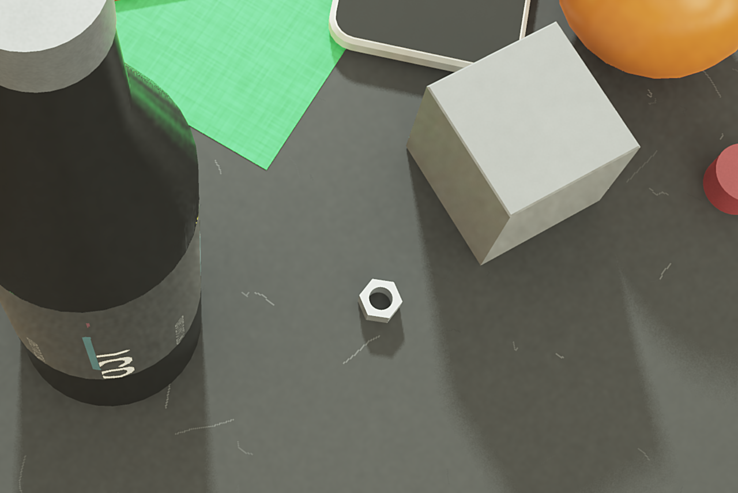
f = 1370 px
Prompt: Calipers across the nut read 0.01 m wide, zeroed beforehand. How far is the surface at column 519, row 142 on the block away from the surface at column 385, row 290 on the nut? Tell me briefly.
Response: Straight line: 0.054 m.

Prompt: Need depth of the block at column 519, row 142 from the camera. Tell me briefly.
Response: Depth: 0.337 m.

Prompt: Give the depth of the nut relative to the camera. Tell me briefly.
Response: 0.358 m from the camera.

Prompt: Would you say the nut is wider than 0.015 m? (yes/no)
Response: no

